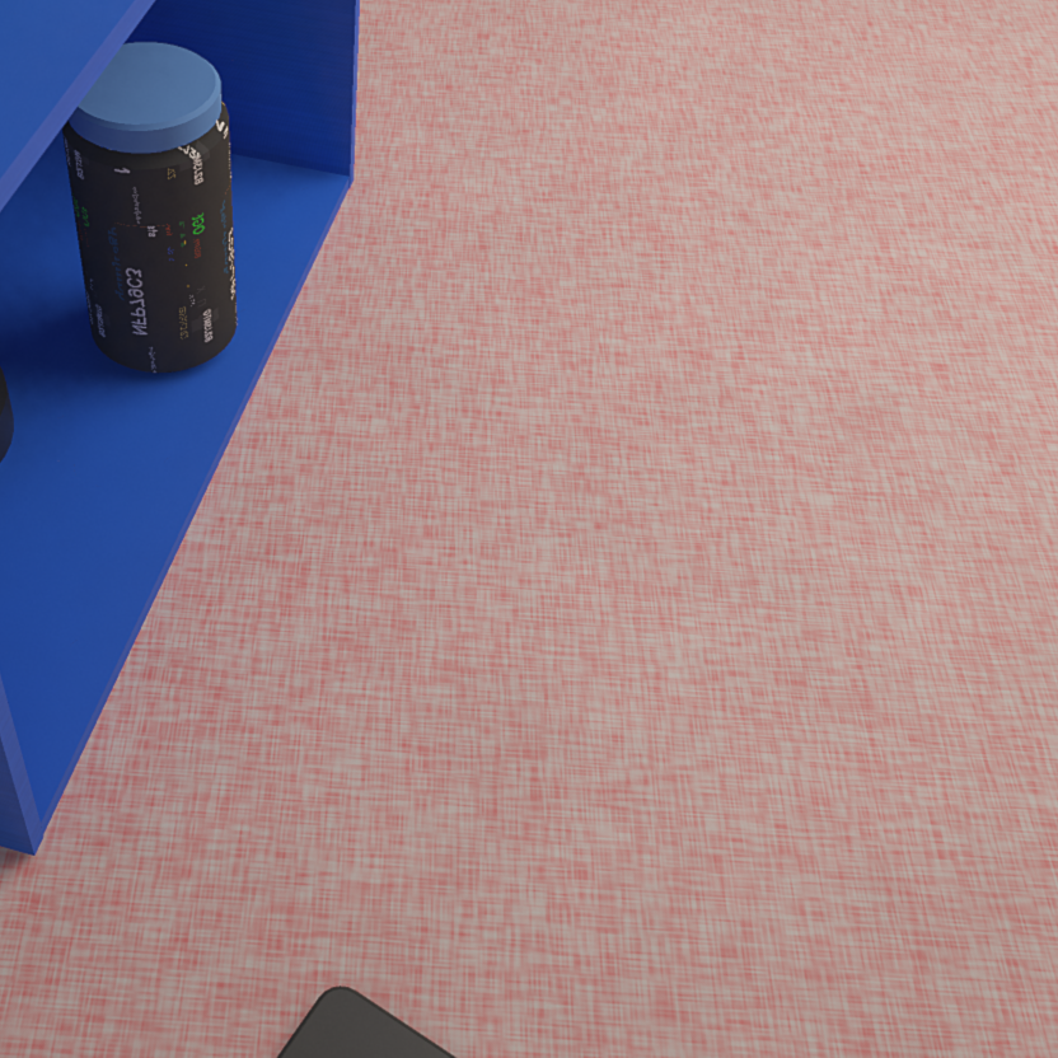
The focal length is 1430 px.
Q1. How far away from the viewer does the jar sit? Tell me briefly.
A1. Around 652 millimetres.

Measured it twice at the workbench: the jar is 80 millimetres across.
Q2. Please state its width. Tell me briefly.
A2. 80 millimetres wide.

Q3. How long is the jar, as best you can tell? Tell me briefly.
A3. It's 173 millimetres long.

